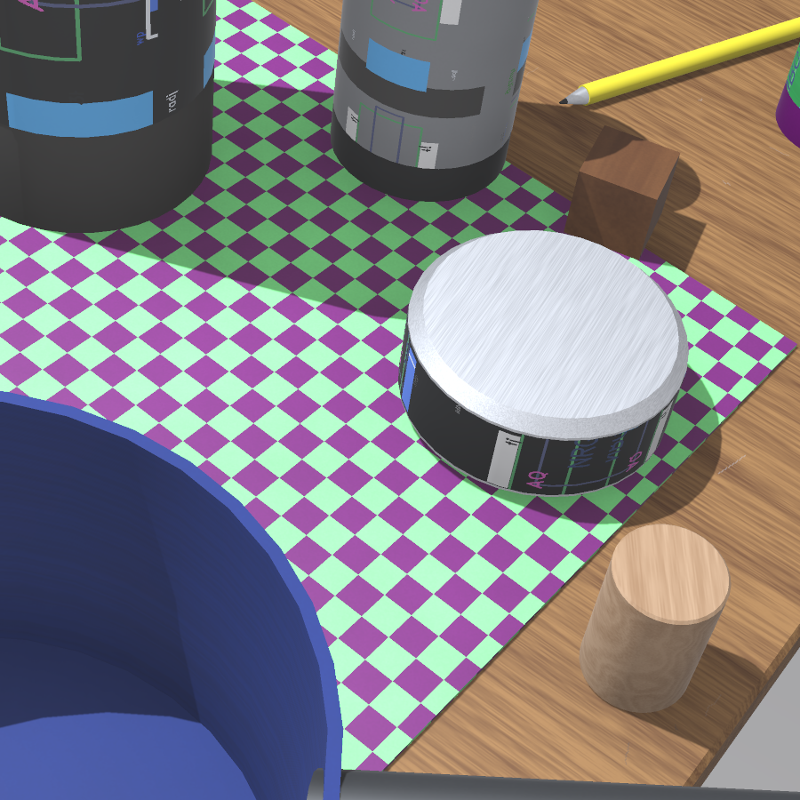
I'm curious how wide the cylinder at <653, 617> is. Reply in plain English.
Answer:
The physical width of the cylinder at <653, 617> comes out to 30mm.
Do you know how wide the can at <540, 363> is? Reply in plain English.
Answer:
Edge to edge, the can at <540, 363> spans 82mm.
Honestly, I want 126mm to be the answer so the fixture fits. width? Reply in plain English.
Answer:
The span of the can at <540, 363> from edge to edge is 82mm.
